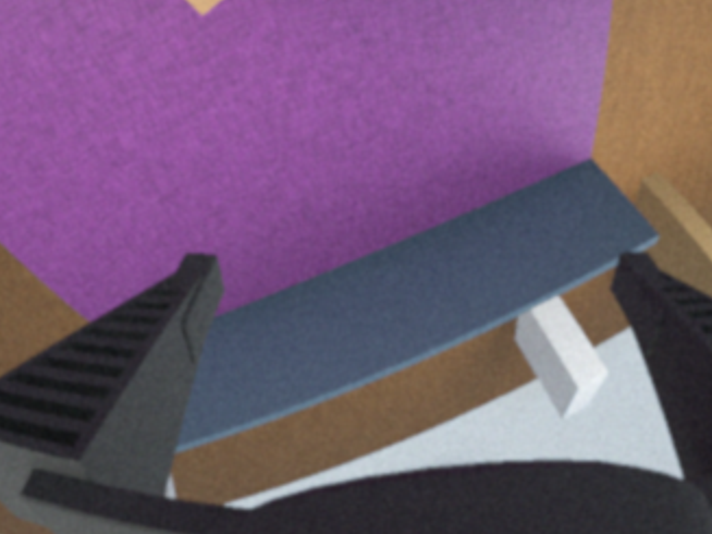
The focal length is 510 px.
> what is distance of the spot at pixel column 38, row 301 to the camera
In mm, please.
Roughly 1650 mm.
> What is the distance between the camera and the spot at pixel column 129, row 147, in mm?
Roughly 460 mm.
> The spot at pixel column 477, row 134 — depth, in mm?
Roughly 607 mm.
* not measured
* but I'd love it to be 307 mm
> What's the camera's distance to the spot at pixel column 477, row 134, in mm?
Roughly 607 mm.
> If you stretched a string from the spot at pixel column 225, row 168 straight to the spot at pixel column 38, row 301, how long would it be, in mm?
Roughly 1565 mm.
